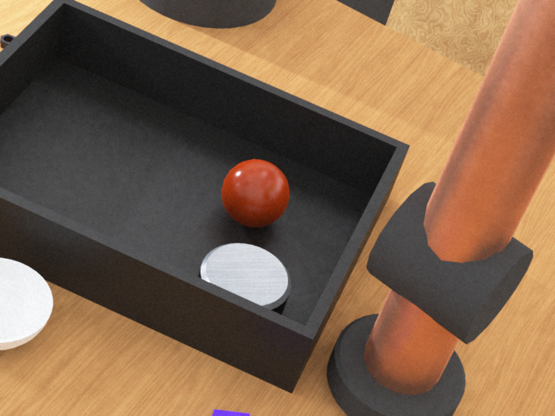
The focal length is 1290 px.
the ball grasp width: 0.2 ft
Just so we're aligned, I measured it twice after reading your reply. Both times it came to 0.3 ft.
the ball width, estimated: 0.3 ft
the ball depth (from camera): 5.7 ft
